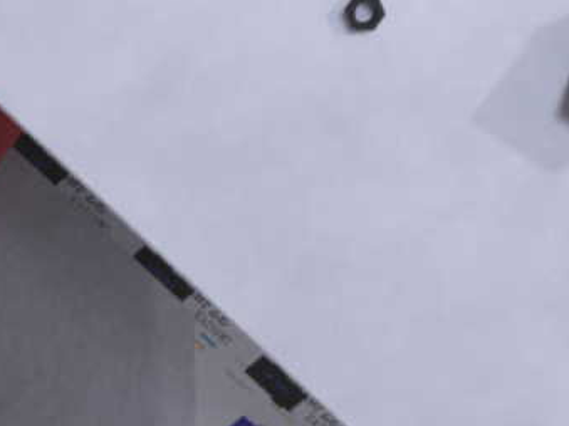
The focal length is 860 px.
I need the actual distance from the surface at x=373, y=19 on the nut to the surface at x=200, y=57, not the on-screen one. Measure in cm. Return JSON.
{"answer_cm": 6.7}
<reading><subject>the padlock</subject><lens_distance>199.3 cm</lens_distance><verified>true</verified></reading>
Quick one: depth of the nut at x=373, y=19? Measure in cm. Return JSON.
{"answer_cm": 32.8}
